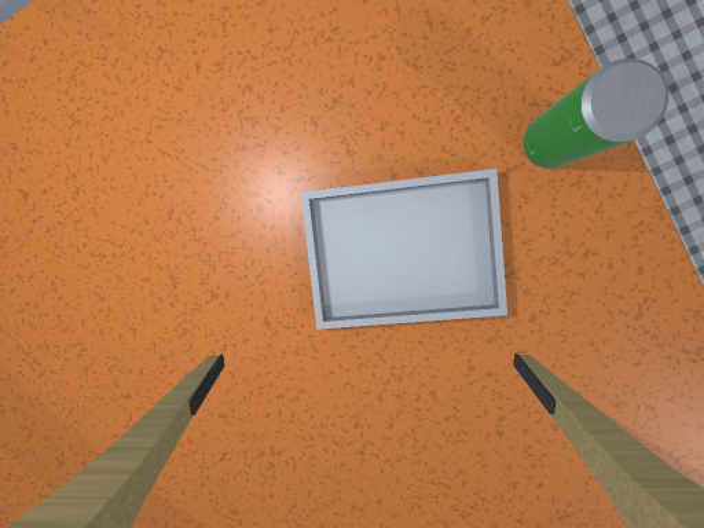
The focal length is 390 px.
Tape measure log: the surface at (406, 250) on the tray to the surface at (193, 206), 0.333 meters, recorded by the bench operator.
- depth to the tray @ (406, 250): 0.569 meters
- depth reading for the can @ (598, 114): 0.355 meters
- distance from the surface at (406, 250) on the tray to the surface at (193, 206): 0.333 meters
